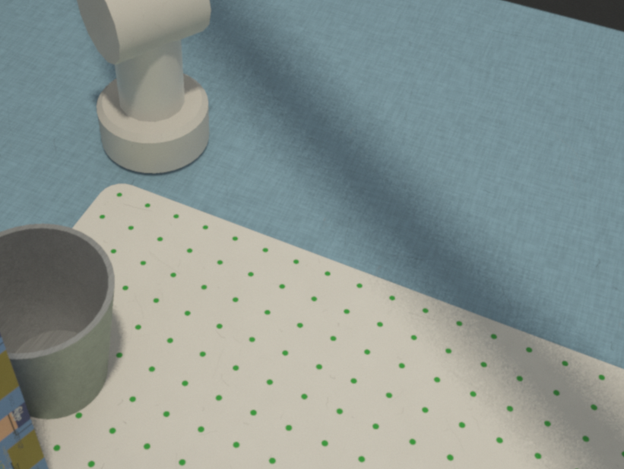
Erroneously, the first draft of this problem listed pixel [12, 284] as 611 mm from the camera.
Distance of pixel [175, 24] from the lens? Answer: 521 mm.
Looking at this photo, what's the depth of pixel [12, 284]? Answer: 473 mm.
